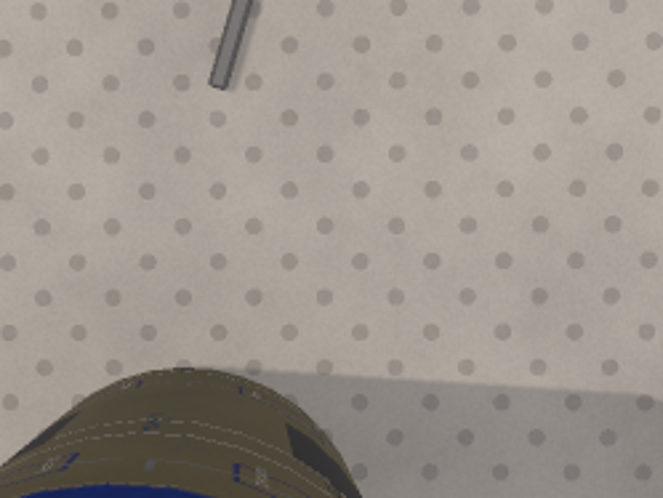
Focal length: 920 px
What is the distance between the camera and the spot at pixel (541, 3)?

7.8 inches

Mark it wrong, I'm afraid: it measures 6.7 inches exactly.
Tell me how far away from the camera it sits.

6.7 inches

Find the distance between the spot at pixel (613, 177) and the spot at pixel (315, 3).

2.4 inches

